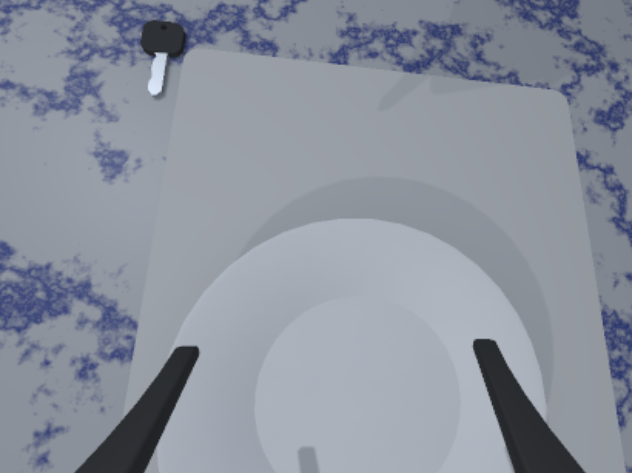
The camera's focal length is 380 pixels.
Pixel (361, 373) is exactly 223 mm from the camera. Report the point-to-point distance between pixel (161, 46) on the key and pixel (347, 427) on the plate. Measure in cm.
It comes to 29.2 cm.

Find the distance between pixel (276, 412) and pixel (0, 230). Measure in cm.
Straight line: 19.9 cm.

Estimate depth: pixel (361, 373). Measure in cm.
The camera is 22.3 cm from pixel (361, 373).

